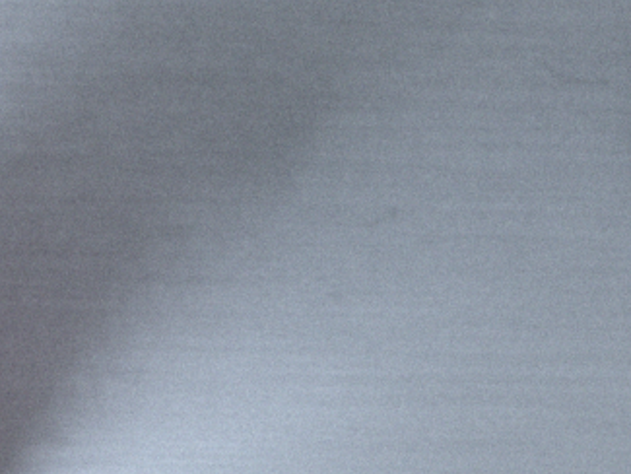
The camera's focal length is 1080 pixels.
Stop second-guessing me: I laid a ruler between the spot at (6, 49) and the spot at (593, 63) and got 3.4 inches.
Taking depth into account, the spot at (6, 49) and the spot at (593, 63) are 3.4 inches apart.
